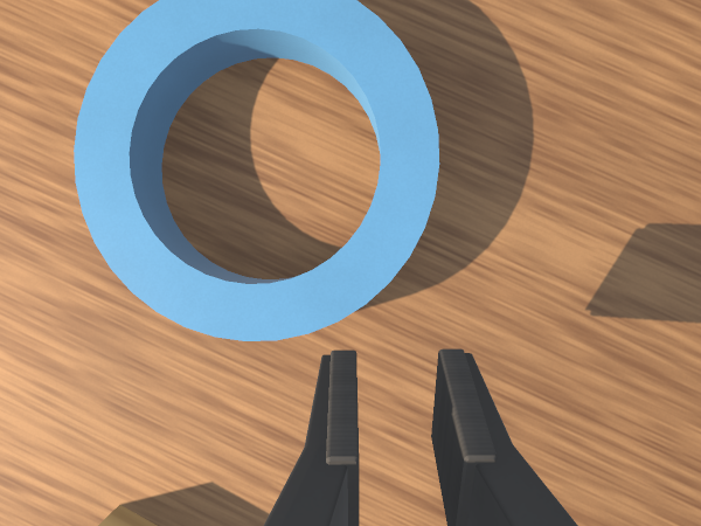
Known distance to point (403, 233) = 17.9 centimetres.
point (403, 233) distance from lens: 17.9 centimetres
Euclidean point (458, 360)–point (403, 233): 6.2 centimetres
